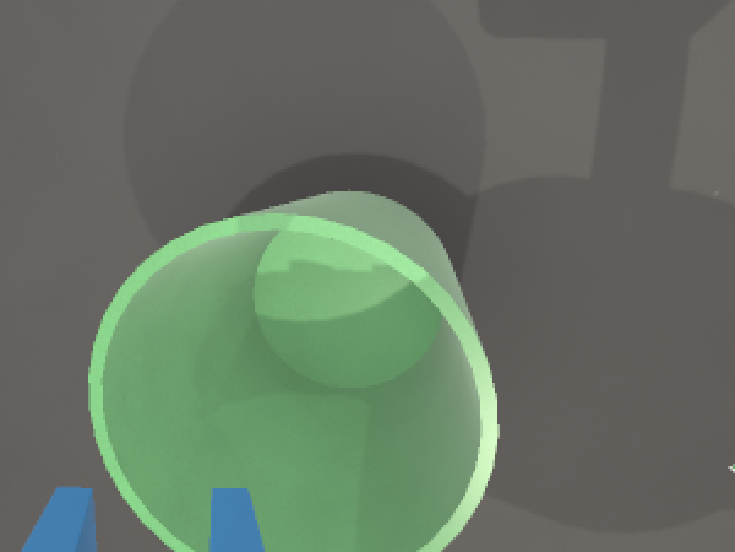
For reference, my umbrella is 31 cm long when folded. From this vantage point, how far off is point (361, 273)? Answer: 26.4 cm
